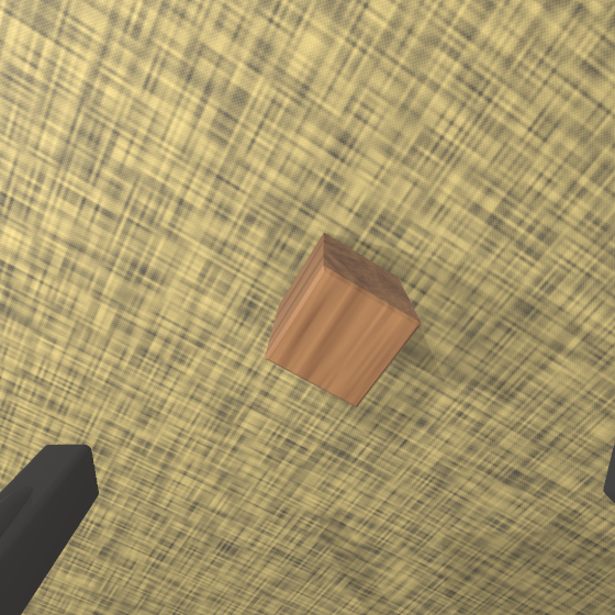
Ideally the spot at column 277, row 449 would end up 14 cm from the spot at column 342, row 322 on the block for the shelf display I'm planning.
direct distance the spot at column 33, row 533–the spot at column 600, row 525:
29 cm.
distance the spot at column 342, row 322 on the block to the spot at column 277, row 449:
12 cm.
